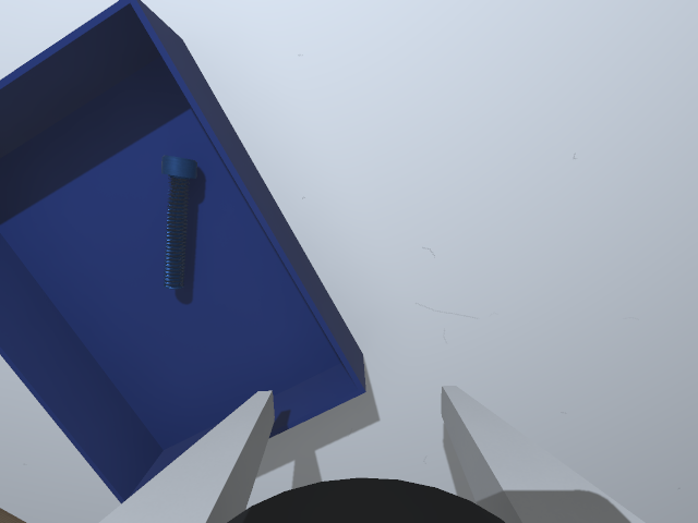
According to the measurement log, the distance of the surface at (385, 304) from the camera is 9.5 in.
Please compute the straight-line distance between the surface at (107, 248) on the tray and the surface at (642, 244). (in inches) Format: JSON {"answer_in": 15}
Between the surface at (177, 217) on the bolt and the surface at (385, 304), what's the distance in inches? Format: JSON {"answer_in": 6.1}
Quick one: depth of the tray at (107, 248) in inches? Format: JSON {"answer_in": 9.1}
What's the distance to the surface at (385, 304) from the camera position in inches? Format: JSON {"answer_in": 9.5}
